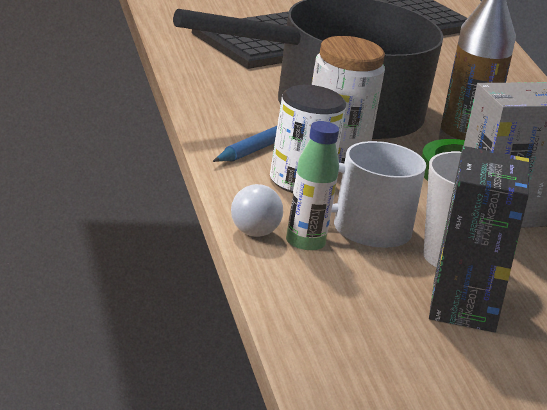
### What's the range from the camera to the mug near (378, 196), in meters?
about 1.78 m

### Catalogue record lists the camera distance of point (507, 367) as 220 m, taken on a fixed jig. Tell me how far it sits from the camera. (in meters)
Roughly 1.62 m. The 220 m figure must have the wrong number or unit.

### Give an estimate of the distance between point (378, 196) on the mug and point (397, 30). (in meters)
about 0.46 m

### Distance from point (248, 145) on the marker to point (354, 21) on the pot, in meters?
about 0.32 m

